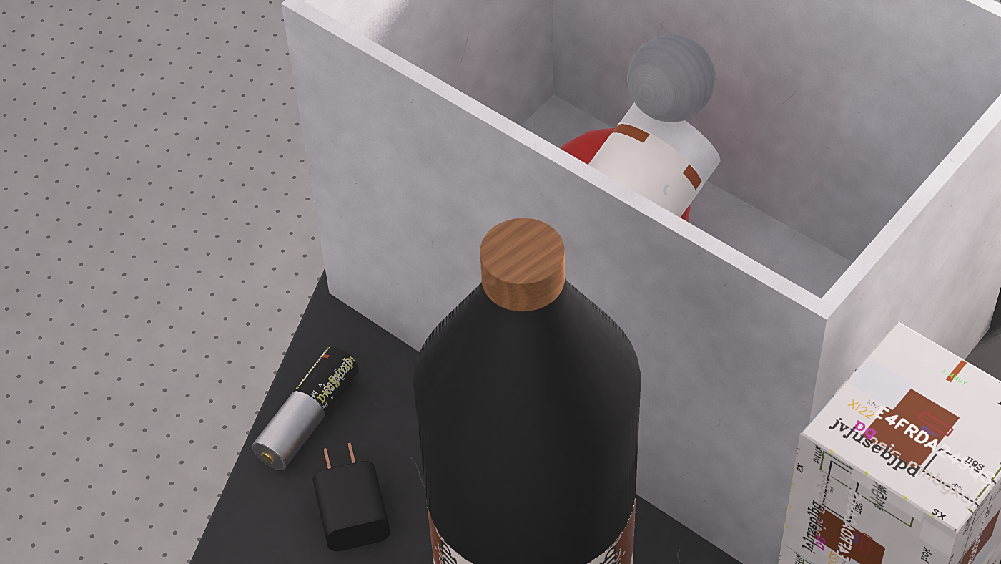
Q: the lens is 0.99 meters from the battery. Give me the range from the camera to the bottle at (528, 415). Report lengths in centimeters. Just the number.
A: 70
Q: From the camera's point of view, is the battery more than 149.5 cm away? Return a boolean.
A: False
